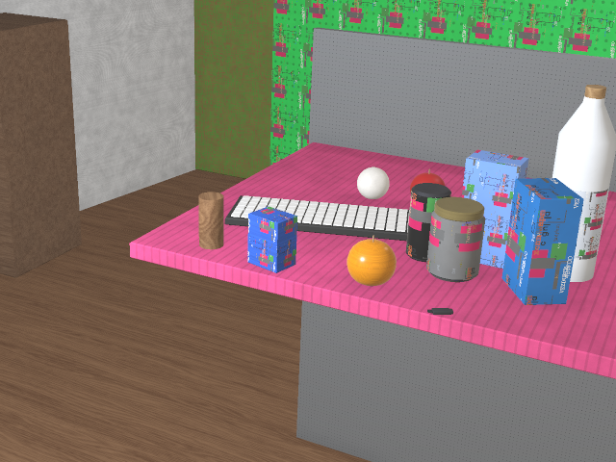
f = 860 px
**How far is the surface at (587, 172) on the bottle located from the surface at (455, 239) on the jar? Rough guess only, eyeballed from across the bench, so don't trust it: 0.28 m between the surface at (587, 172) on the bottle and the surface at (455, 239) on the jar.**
0.22 m

